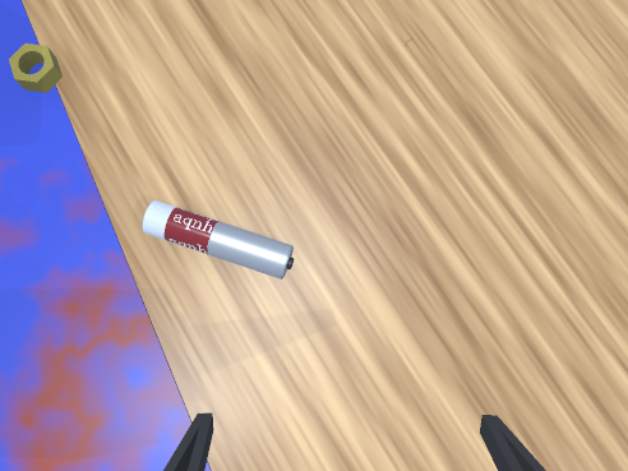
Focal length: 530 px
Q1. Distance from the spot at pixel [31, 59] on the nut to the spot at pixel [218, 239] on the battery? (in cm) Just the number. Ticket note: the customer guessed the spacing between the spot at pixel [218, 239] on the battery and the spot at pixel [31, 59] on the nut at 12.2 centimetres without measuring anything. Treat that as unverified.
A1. 8.9

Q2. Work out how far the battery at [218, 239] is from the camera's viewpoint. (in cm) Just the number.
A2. 15.2

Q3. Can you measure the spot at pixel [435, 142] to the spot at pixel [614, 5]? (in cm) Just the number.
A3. 7.9

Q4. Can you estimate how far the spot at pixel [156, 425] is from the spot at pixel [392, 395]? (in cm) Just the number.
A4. 6.8

